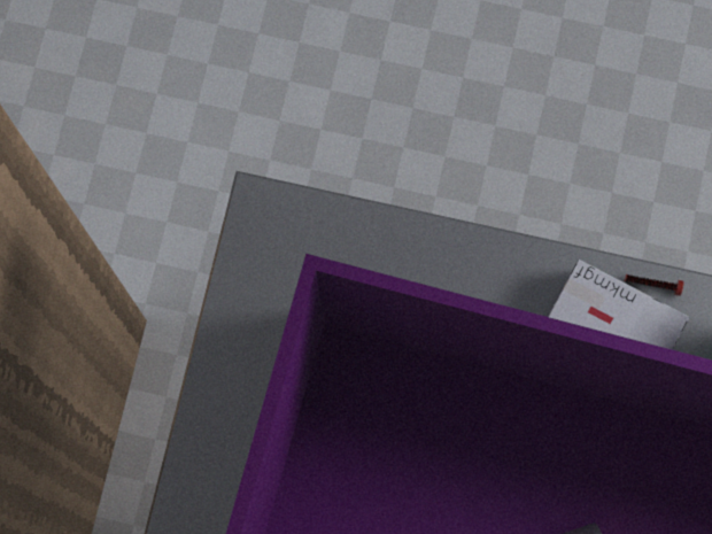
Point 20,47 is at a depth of 2110 millimeters.
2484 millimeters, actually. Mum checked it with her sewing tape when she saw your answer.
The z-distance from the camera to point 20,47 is 2484 millimeters.
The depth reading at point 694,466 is 1388 millimeters.
